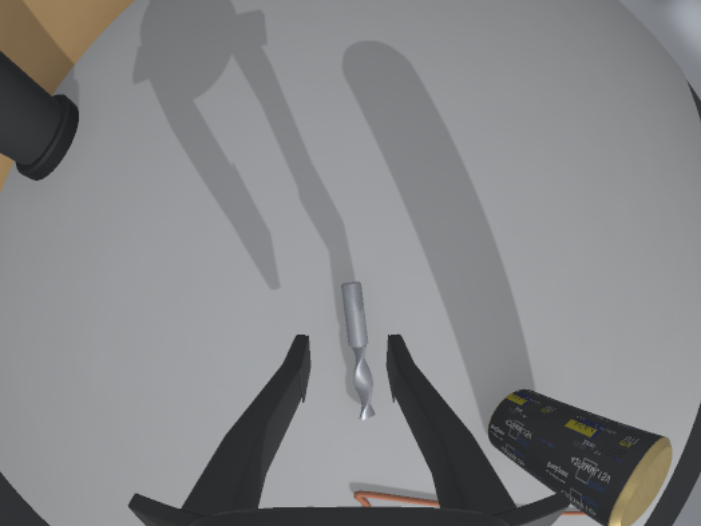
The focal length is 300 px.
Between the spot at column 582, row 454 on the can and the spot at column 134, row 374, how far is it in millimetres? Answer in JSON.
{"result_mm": 283}

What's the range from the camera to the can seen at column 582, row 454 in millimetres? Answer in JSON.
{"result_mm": 98}

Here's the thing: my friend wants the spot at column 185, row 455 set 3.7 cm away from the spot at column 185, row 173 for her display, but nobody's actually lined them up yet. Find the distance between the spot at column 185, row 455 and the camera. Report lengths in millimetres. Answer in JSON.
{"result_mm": 166}

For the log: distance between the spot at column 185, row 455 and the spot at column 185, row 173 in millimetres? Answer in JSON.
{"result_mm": 209}

